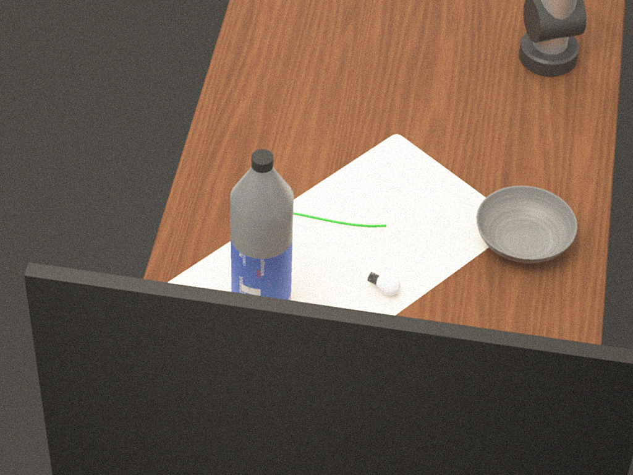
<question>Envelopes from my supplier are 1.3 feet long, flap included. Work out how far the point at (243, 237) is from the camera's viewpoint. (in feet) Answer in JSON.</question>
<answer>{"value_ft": 7.9}</answer>
